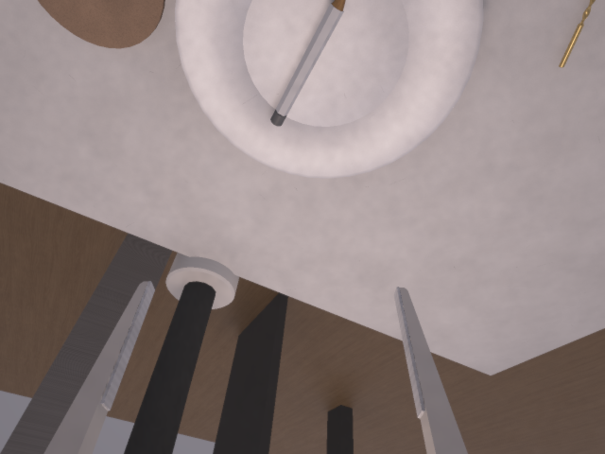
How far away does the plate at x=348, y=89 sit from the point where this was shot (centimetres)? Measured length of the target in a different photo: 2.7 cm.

29.8

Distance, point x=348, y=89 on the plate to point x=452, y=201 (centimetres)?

16.2

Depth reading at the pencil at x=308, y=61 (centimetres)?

27.2

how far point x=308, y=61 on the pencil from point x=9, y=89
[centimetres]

26.6

